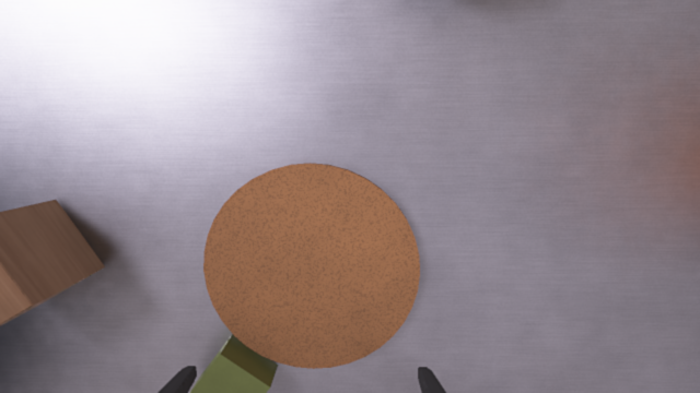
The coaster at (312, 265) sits 160 millimetres from the camera.
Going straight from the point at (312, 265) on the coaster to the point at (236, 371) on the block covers 58 millimetres.
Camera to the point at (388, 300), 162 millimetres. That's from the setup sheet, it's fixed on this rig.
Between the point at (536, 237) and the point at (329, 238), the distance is 94 millimetres.
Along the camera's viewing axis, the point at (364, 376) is 174 millimetres out.
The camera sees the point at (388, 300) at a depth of 162 millimetres.
